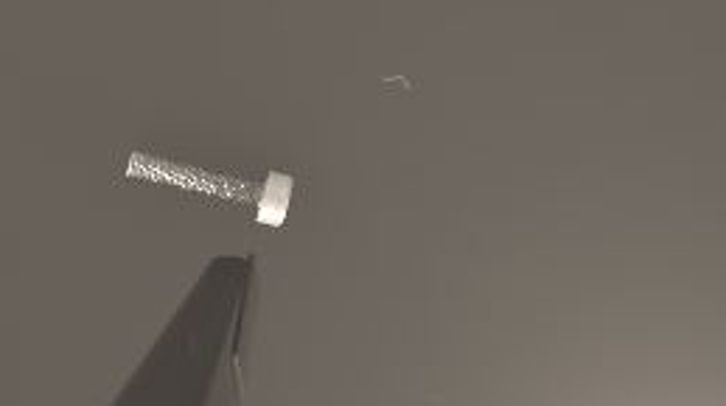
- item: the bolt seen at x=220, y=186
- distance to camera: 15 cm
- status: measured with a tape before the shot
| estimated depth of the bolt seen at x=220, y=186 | 15 cm |
